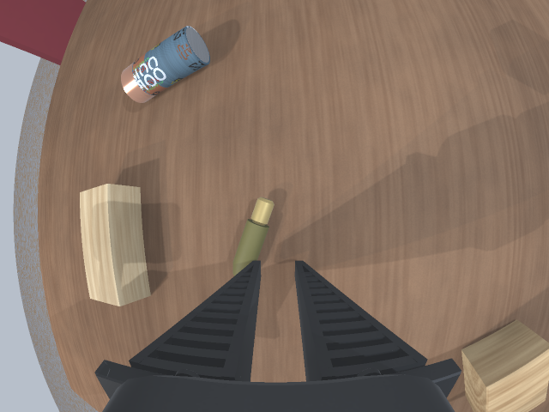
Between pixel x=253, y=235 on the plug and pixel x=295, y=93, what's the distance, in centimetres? 8.6 cm
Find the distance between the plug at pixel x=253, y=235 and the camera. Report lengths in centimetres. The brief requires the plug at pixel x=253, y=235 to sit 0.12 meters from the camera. 13.2 cm
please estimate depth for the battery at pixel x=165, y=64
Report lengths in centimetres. 13.8 cm
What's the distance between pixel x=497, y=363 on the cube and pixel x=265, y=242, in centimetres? 14.8 cm
